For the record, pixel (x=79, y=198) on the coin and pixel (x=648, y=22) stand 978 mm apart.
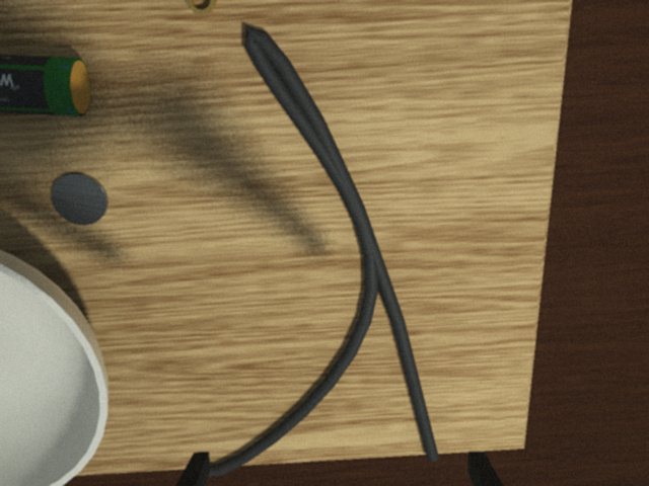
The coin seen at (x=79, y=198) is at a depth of 242 mm.
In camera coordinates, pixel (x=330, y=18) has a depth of 216 mm.
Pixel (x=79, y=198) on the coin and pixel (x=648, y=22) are 978 mm apart.
